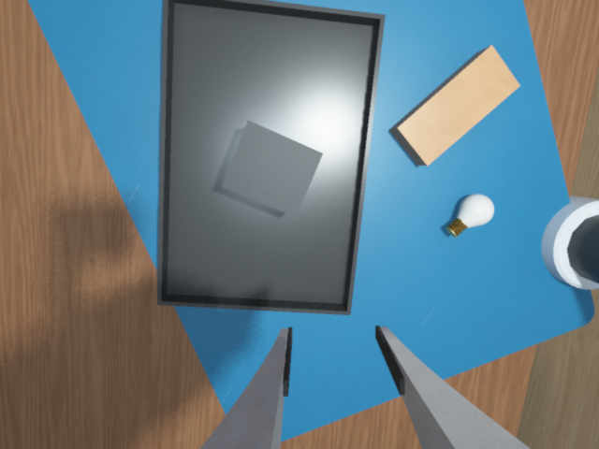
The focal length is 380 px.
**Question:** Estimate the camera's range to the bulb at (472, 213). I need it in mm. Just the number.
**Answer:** 349

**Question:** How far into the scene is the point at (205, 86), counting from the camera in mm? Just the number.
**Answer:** 335

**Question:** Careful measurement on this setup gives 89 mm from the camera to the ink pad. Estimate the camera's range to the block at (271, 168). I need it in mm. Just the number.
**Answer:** 295

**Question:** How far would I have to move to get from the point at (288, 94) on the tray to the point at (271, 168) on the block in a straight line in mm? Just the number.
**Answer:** 87

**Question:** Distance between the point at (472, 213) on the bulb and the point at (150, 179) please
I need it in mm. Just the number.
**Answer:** 297

